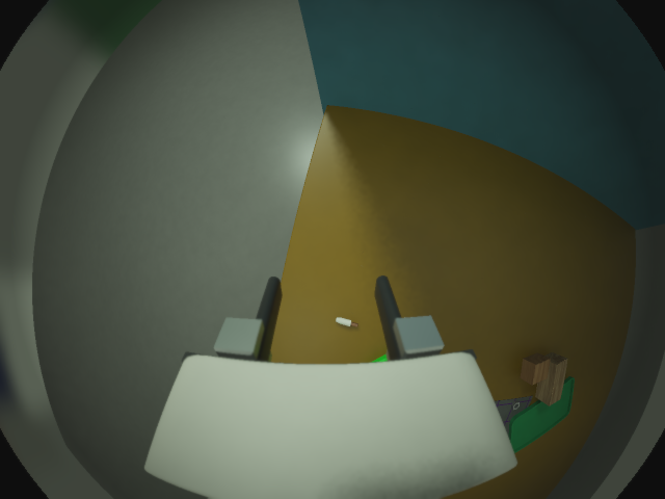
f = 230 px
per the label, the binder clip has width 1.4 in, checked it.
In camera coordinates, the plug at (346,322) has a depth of 12.7 in.
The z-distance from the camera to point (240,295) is 38.7 in.
